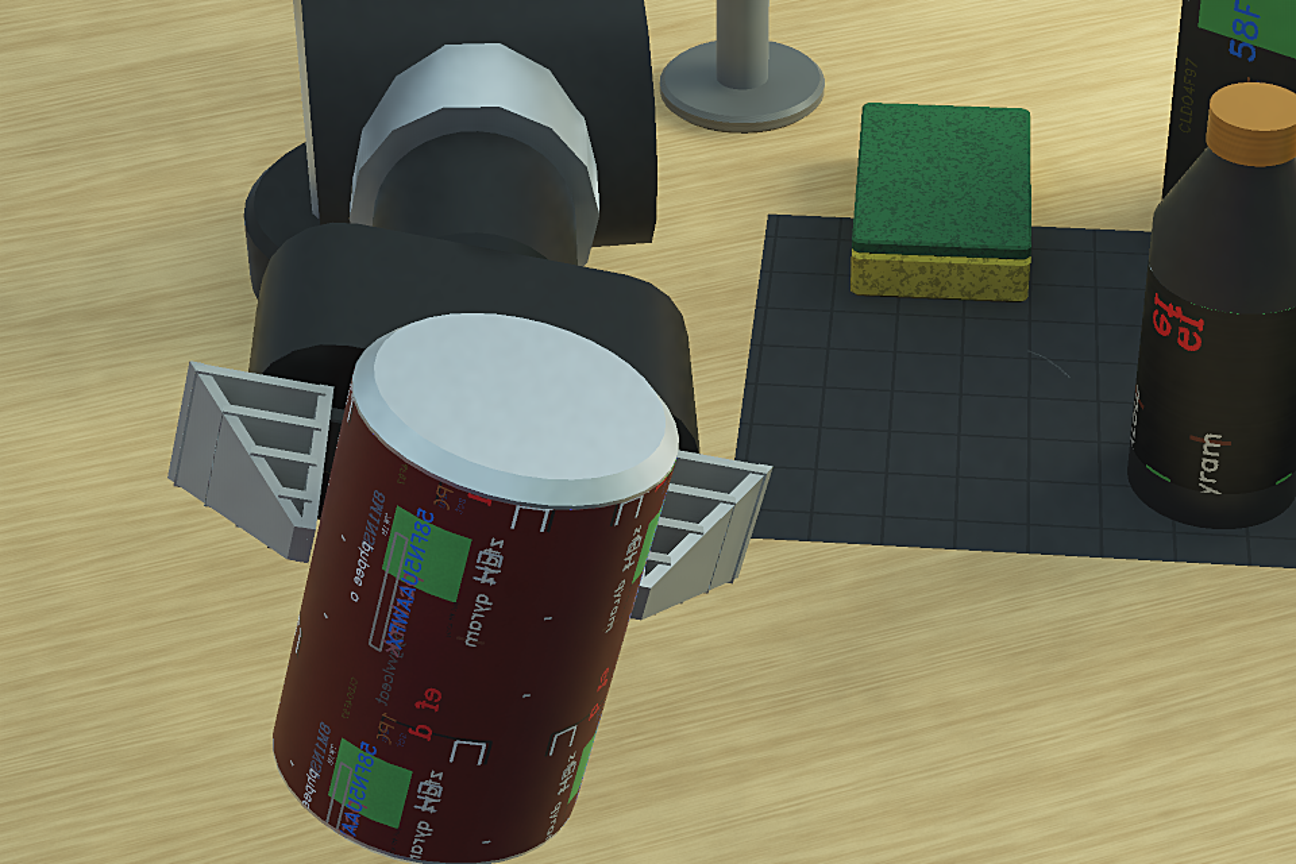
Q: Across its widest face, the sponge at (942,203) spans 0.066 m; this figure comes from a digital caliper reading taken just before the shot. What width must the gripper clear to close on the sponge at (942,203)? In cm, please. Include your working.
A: True size = 6.6 cm (from the question)
Answer: 6.6 cm
